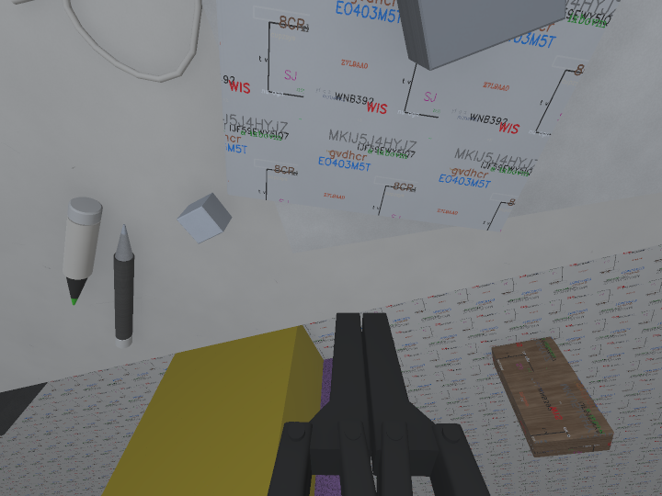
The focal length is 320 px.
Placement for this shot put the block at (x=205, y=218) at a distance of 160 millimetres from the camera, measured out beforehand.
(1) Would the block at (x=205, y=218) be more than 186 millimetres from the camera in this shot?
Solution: No.
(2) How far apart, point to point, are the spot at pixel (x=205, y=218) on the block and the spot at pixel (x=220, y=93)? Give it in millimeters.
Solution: 58
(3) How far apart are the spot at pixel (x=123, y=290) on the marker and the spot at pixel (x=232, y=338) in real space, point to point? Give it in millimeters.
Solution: 79
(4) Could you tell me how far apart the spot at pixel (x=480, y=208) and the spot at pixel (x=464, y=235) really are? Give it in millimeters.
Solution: 36
